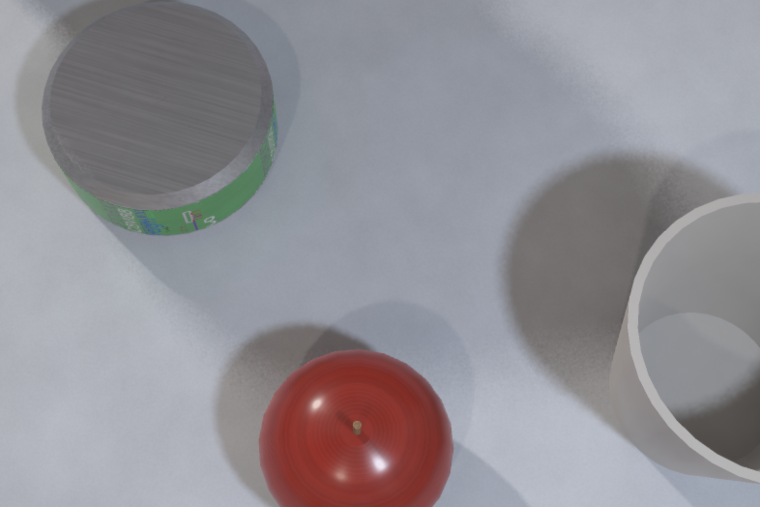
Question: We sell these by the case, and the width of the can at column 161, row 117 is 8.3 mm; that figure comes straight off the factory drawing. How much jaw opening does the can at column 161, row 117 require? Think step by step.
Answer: 8.3 mm can't be right, so I'll go by the picture.
Distance from the camera ≈ 37.7 cm
Edges: (61, 169), (266, 66)
Size in the image = √((266 - 61)² + (169 - 66)²) = 229 px
Focal length ≈ 1040 px
Actual size = distance from the camera × size in the image / focal length = 37.7 × 229 / 1040 = 8.3 cm
